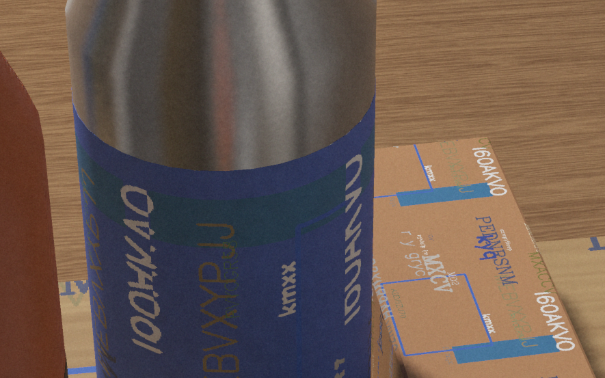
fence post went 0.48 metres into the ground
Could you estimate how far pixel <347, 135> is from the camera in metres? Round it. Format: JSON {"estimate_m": 0.39}
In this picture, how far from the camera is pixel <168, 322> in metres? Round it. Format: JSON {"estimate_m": 0.4}
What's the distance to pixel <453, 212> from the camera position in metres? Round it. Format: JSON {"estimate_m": 0.49}
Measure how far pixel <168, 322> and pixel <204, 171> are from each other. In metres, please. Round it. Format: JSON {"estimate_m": 0.04}
